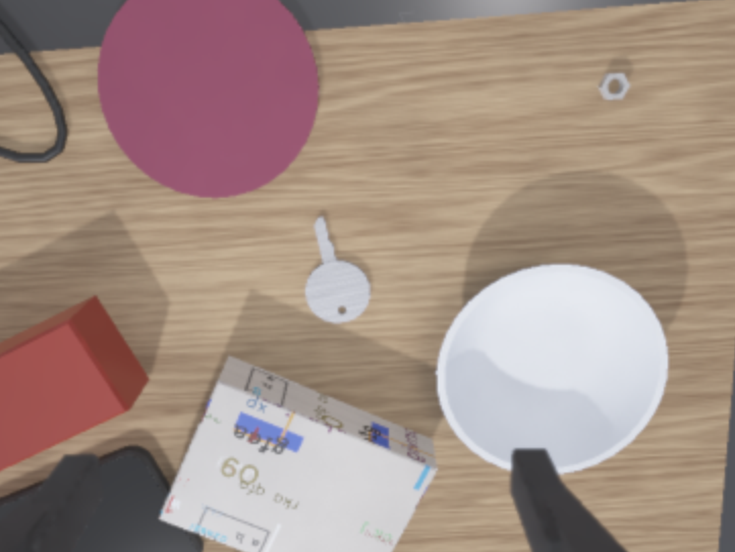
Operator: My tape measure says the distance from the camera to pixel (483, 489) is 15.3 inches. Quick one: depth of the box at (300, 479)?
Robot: 13.9 inches.
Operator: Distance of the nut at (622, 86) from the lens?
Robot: 12.8 inches.
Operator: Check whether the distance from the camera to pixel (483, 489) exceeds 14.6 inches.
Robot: Yes.
